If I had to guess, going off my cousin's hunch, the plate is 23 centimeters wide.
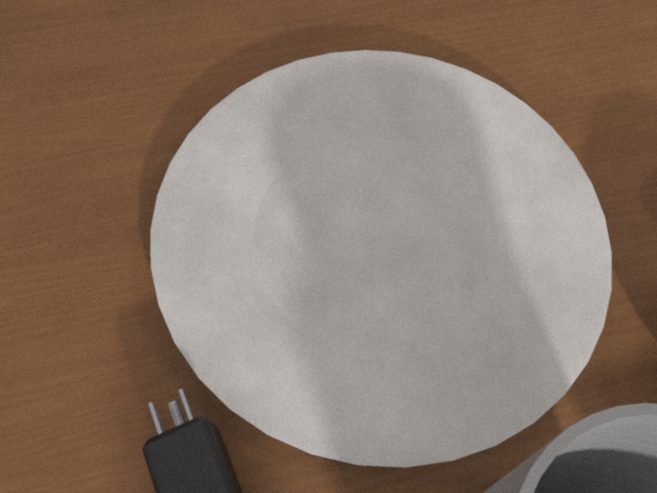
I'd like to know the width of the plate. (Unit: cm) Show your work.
Distance ≈ 27.6 cm
Edges: (154, 213), (608, 304)
Apparent size = √((608 − 154)² + (304 − 213)²) = 463 px
Focal length ≈ 580 px
True size = distance × apparent size / focal length = 27.6 × 463 / 580 = 22.0 cm
